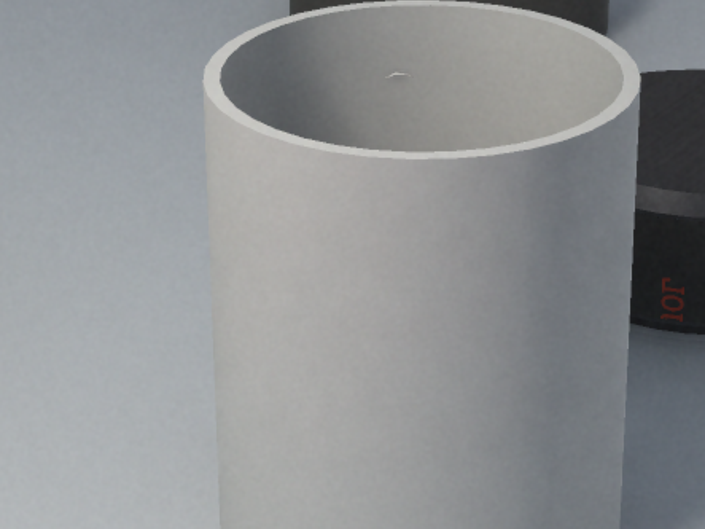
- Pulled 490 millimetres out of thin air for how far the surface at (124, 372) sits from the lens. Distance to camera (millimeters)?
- 521 millimetres.
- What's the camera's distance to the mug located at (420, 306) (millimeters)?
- 401 millimetres.
